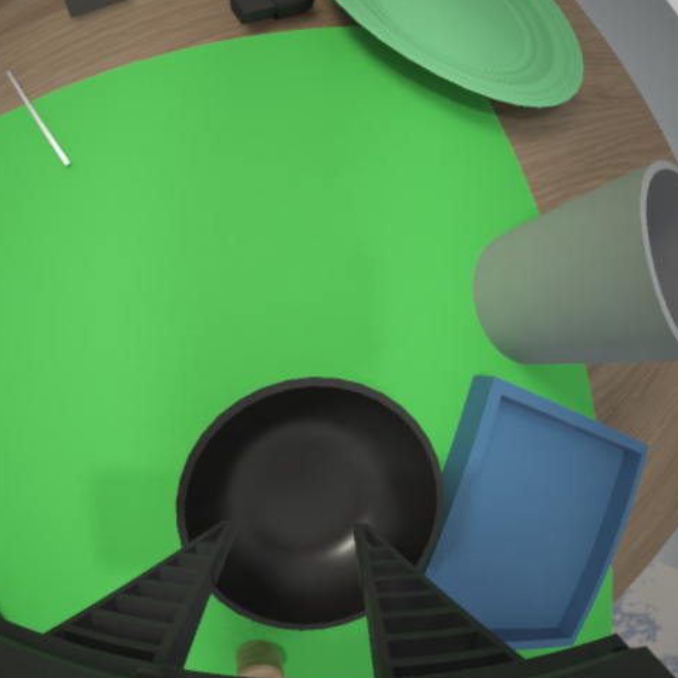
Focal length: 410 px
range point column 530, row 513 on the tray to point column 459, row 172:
17.4 centimeters.
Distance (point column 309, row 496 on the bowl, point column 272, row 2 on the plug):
23.3 centimeters.
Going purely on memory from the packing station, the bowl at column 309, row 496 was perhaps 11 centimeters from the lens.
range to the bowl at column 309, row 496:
15.5 centimeters.
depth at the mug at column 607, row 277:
10.7 centimeters.
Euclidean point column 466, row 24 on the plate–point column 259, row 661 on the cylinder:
35.1 centimeters.
